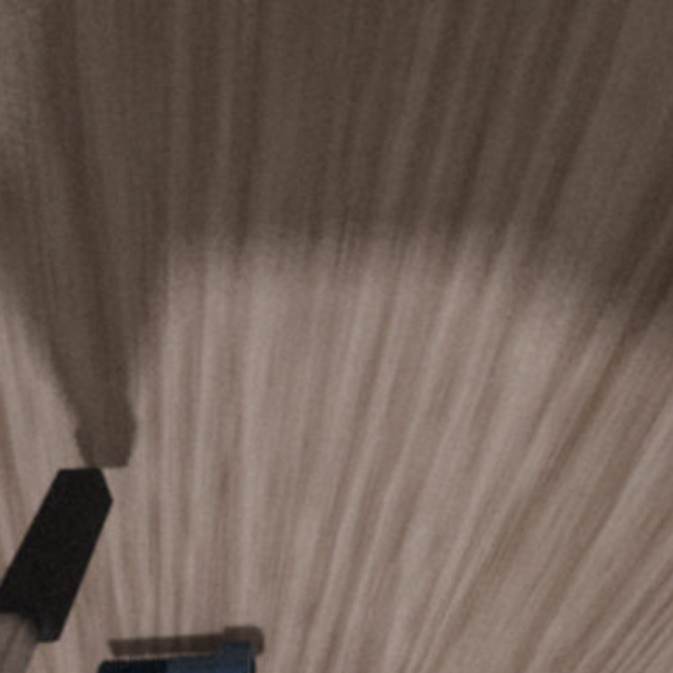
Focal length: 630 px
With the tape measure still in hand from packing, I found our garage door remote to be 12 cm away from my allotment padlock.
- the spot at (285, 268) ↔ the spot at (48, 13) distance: 4 cm
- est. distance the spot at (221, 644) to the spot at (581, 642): 8.5 cm
